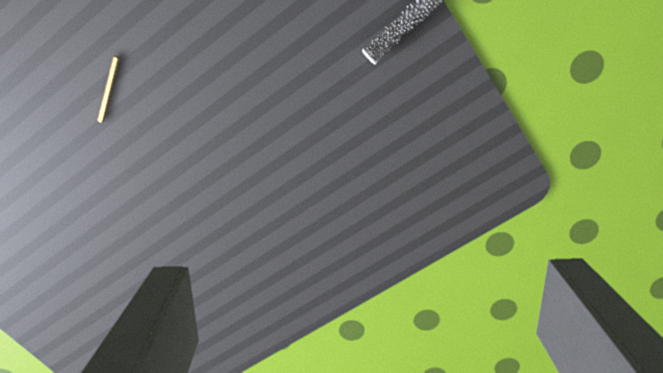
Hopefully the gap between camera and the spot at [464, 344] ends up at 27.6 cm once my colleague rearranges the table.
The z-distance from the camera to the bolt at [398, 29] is 29.2 cm.
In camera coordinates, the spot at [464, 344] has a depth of 40.5 cm.
